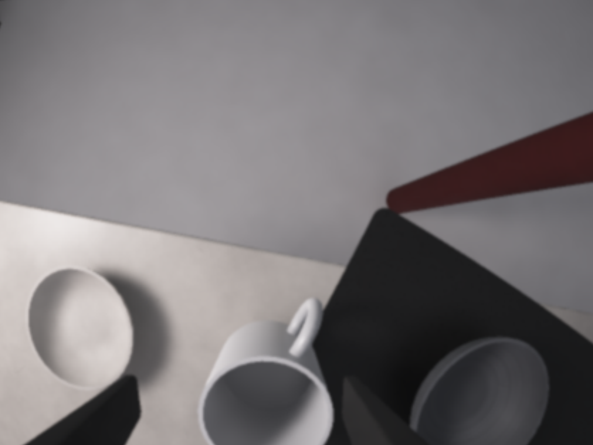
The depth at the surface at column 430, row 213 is 48.1 inches.
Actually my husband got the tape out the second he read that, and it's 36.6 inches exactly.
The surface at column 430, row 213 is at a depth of 36.6 inches.
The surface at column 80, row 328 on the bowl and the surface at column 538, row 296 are 45.4 inches apart.
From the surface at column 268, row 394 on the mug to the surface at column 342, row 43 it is 37.2 inches.
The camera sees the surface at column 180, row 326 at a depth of 9.2 inches.
